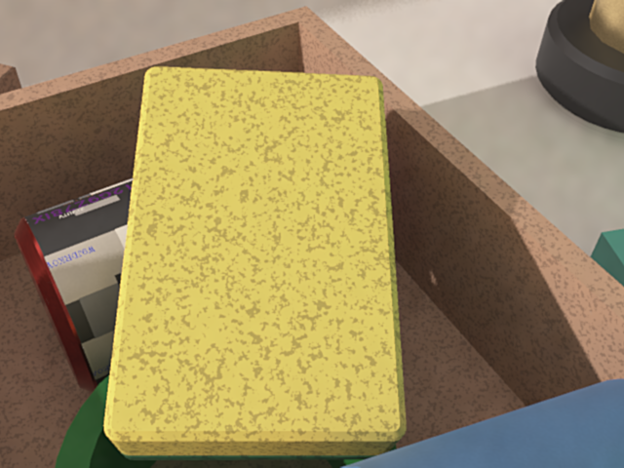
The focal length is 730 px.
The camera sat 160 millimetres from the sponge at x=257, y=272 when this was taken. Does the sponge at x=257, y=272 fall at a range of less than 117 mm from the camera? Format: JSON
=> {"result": false}
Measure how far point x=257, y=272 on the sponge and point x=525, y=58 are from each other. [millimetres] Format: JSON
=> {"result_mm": 247}
